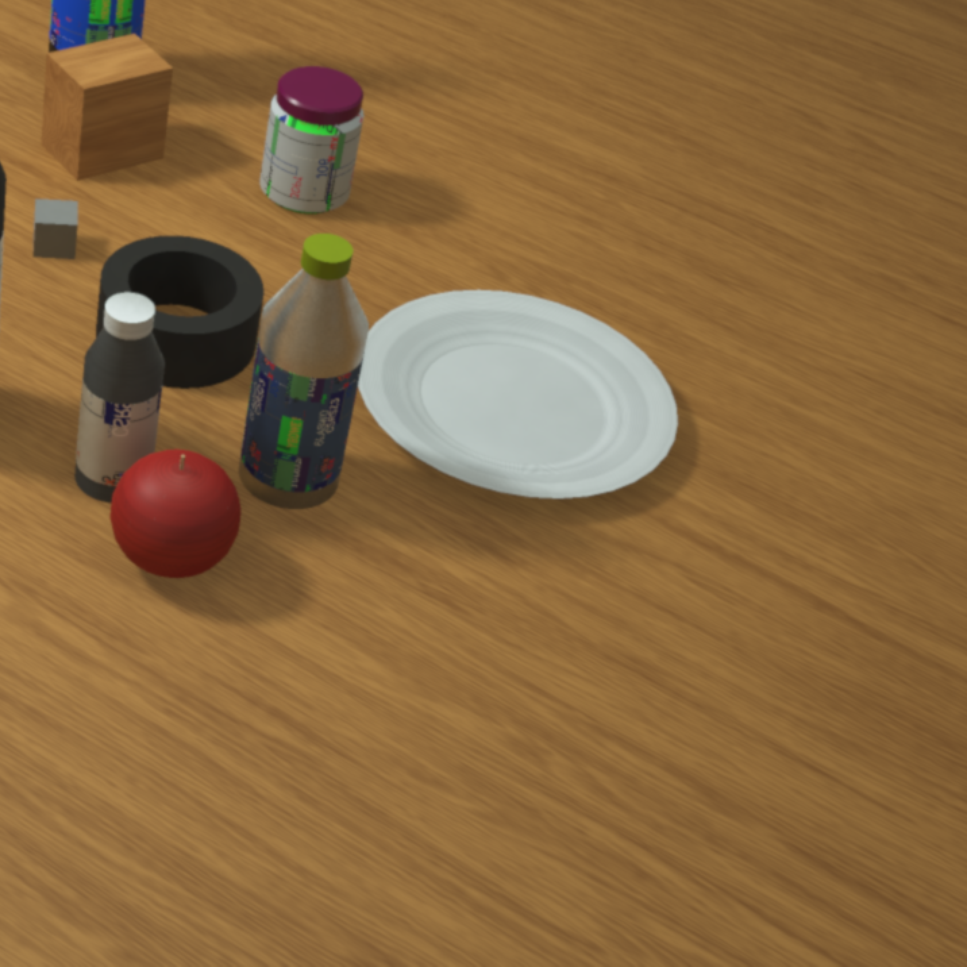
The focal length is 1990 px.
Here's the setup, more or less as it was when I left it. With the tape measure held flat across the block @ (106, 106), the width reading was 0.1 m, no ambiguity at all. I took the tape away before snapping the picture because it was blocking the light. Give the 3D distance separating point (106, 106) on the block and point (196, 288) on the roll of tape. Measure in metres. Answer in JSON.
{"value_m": 0.19}
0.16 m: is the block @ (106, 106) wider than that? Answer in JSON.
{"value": false}
